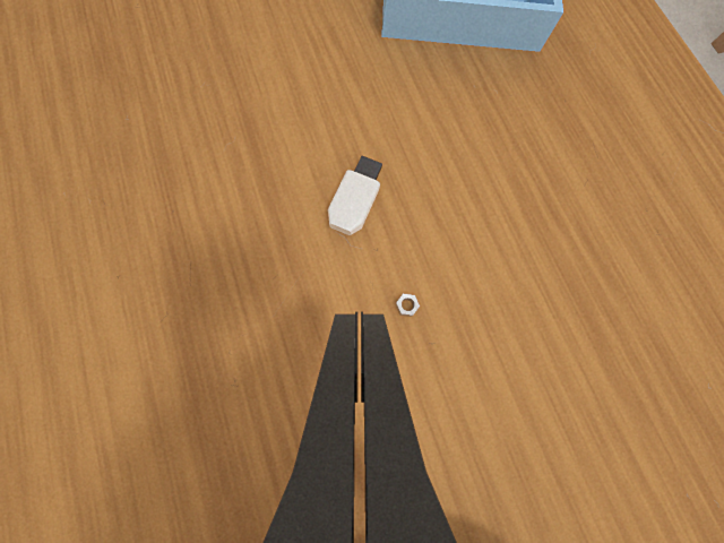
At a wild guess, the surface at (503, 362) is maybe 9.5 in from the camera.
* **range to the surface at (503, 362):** 7.1 in
